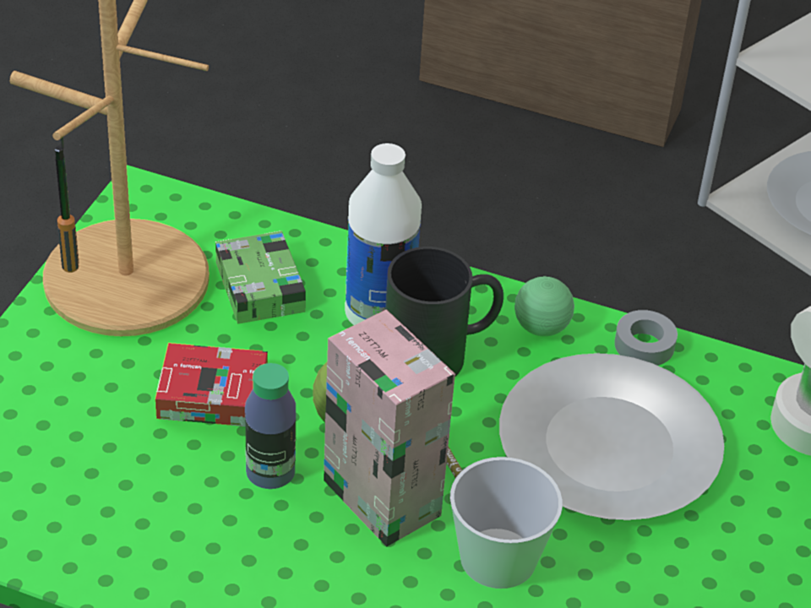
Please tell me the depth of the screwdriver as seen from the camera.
about 1.62 m
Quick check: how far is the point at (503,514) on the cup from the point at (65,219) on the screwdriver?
about 0.46 m
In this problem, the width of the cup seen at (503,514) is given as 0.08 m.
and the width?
0.08 m
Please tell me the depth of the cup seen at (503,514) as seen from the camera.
about 1.46 m
